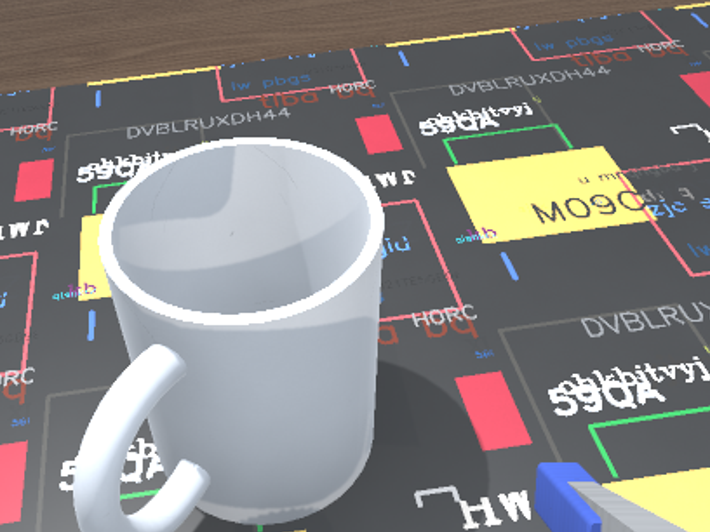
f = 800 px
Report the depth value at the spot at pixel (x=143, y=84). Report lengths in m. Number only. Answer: 0.394
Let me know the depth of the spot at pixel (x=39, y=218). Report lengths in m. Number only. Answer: 0.32
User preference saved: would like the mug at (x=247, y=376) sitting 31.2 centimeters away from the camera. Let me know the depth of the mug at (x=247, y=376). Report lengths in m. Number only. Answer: 0.178
